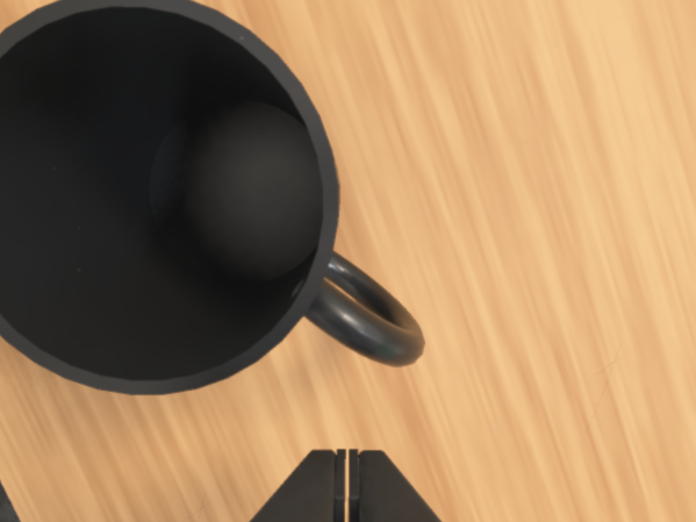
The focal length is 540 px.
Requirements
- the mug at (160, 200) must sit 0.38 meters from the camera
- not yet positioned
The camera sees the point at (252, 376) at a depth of 0.22 meters.
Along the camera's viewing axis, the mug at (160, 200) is 0.2 meters out.
